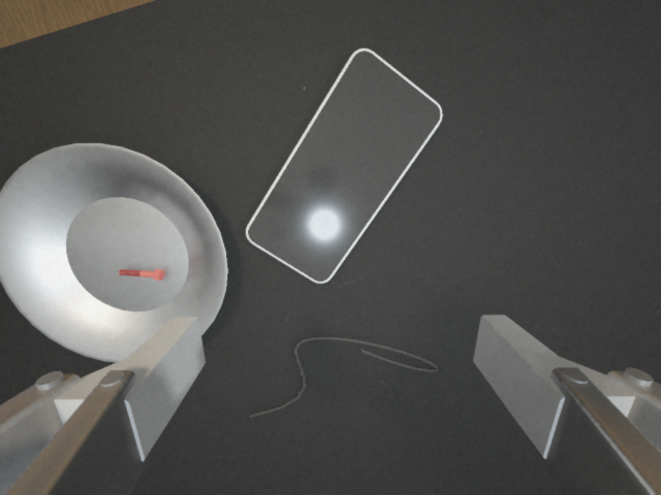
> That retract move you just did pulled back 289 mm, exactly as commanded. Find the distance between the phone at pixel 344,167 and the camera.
201 mm
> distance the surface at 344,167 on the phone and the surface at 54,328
251 mm
